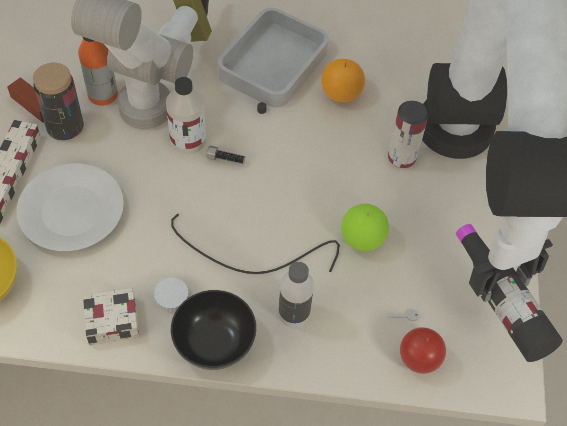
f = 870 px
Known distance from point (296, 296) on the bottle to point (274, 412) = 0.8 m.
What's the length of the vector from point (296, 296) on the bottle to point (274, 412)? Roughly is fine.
The answer is 0.8 m.

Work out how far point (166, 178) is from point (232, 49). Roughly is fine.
Straight line: 0.3 m.

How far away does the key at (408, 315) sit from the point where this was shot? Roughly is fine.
Depth: 1.3 m.

